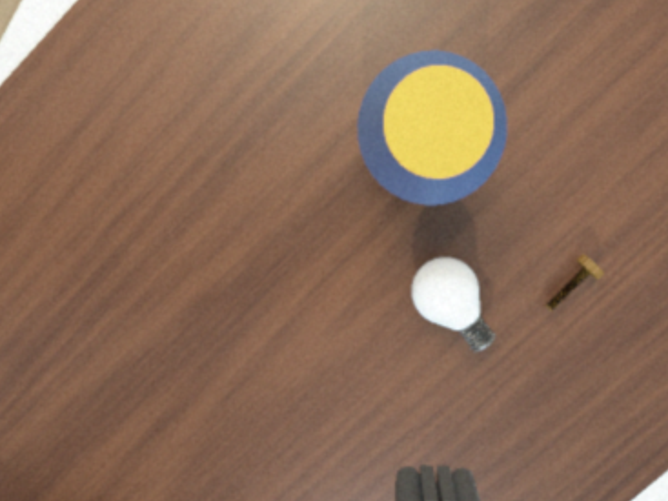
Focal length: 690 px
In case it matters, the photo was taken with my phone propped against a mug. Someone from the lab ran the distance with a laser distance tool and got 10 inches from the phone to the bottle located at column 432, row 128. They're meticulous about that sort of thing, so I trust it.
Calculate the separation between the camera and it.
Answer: 10 inches.
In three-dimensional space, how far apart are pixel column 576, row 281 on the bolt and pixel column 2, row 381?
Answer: 13.2 inches.
